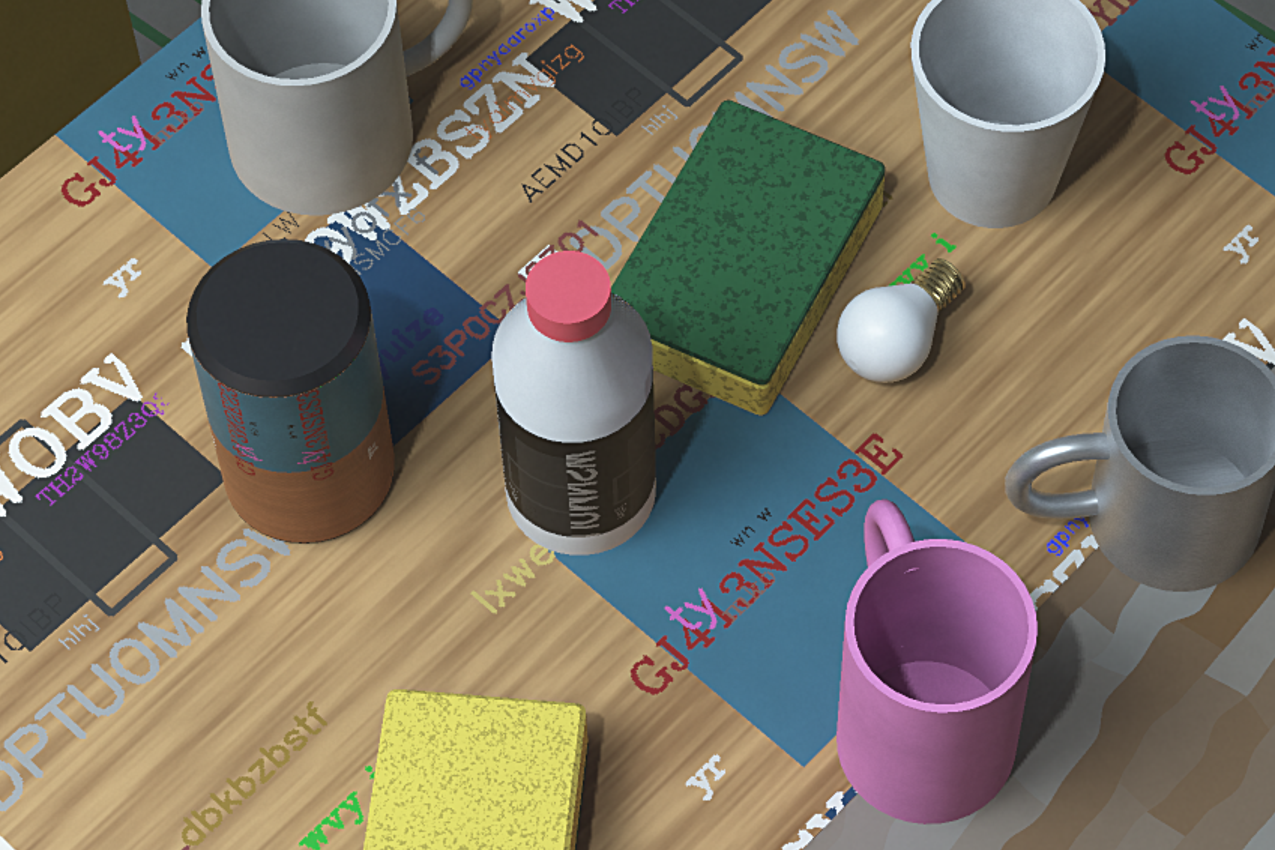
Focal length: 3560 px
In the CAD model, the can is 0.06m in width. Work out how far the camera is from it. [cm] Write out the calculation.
Physical span ≈ 6.0 cm (your figure)
Edge pixels: (206, 412), (381, 370)
Apparent span = √((381 − 206)² + (412 − 370)²) = 180 px
Depth = focal length × physical span ÷ apparent span = 3560 × 6.0 ÷ 180 = 118.7 cm
